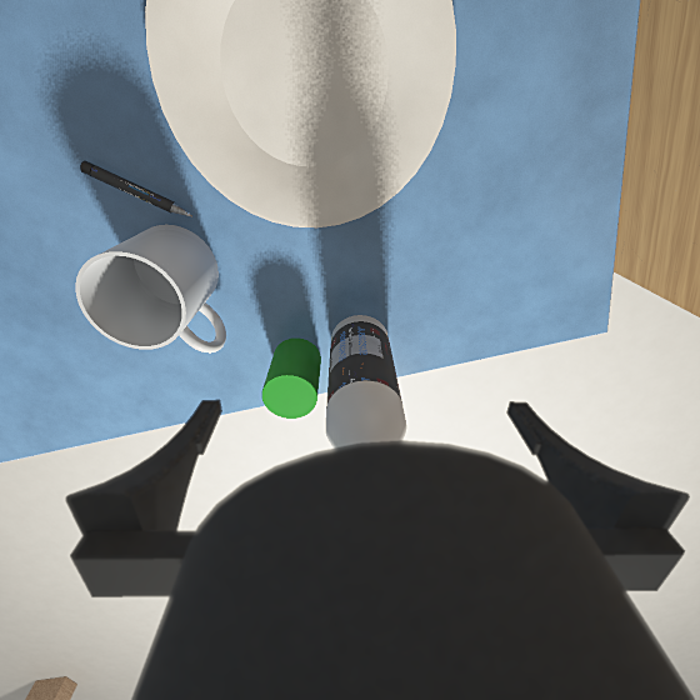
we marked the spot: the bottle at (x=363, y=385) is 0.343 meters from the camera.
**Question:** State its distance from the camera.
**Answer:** 0.343 meters.

